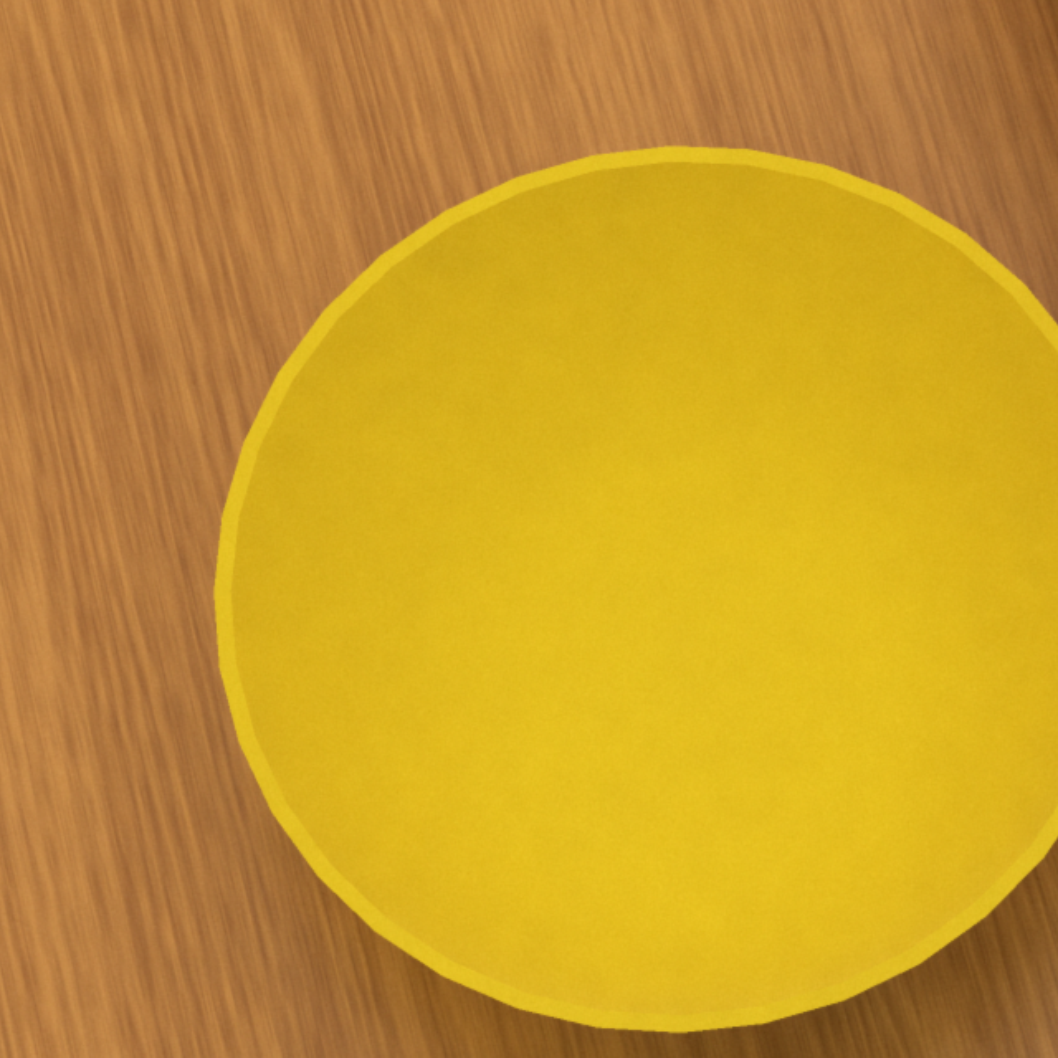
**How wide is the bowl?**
I'd say 6.3 in.

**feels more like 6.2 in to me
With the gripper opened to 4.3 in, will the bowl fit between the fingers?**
No.

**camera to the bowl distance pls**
The camera is 40.5 in from the bowl.

